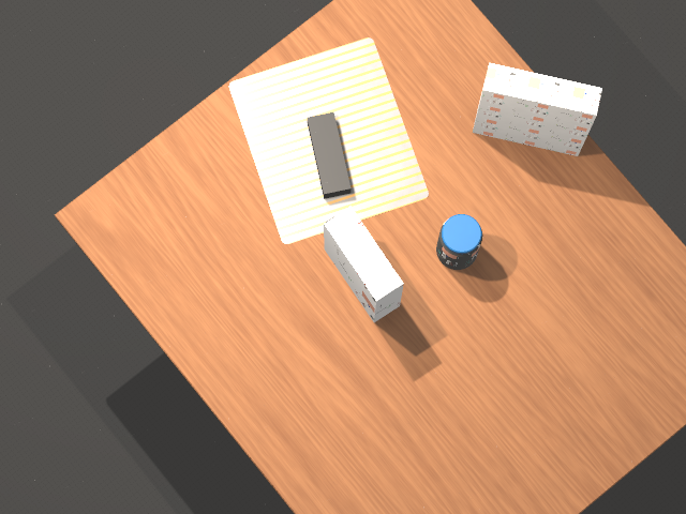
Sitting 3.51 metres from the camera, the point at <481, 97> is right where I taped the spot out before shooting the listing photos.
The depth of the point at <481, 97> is 3.51 metres.
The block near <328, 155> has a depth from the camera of 3.68 metres.
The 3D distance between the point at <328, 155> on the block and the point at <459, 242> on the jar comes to 0.32 metres.
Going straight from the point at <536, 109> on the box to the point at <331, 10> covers 0.51 metres.
